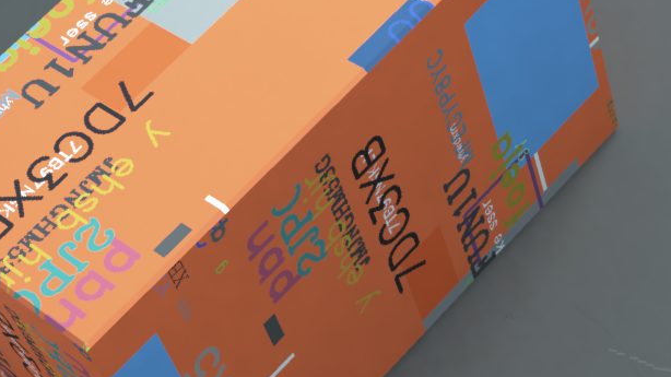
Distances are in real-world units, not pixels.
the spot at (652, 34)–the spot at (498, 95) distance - 6.6 cm.
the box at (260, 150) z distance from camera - 33.5 cm.
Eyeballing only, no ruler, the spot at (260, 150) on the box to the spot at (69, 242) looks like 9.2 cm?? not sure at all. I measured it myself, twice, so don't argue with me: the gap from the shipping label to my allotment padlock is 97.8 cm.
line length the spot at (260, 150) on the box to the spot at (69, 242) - 3.6 cm.
